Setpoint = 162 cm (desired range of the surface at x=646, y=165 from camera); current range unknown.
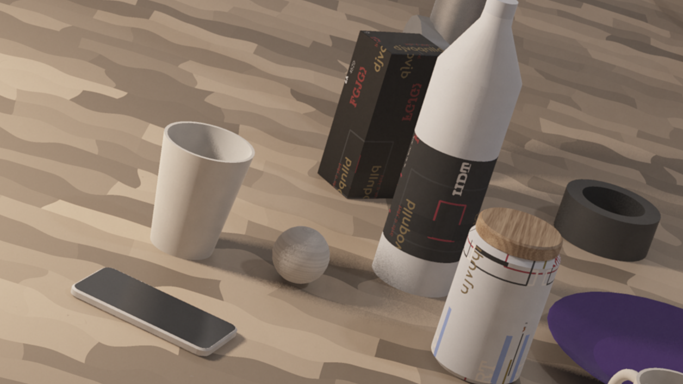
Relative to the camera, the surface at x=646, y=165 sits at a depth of 257 cm.
